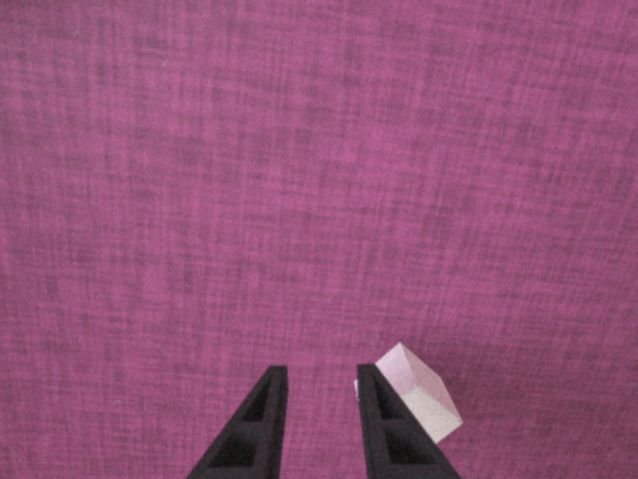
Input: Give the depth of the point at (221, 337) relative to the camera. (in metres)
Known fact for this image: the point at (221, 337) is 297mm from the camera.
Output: 0.297
